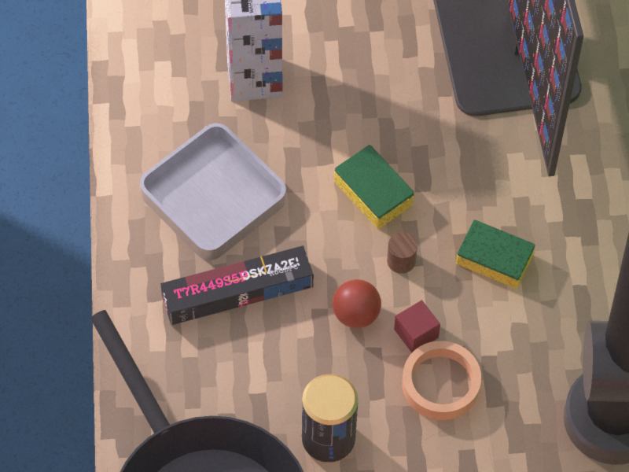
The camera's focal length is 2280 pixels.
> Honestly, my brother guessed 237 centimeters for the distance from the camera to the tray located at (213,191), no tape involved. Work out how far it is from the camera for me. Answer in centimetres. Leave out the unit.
296
